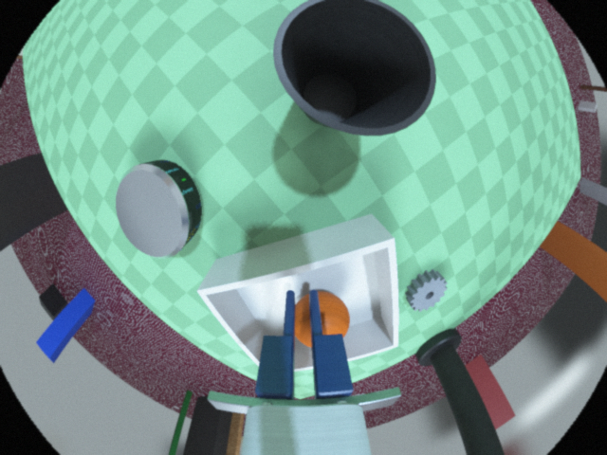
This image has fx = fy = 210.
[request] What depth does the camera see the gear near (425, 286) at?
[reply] Roughly 194 mm from the viewpoint.
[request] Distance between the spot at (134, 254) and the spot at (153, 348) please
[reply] Around 1891 mm, point to point.
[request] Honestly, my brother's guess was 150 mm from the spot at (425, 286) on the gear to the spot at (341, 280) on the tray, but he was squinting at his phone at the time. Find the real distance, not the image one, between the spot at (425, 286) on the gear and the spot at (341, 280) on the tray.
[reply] Roughly 96 mm in a straight line.
